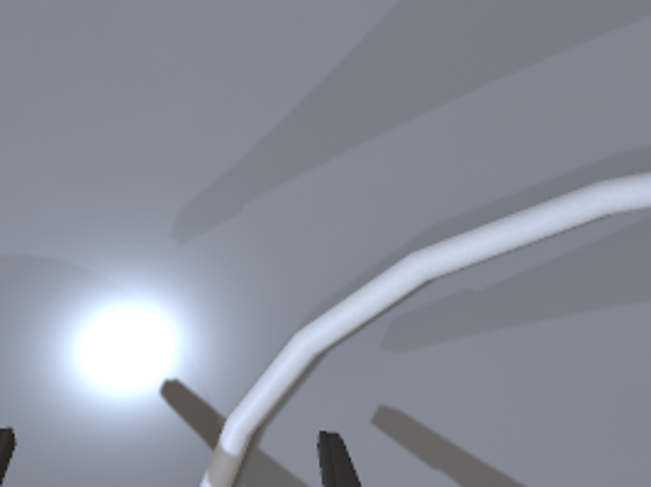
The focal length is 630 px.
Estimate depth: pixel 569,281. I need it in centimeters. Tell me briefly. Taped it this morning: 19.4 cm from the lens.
That's 19.4 cm.
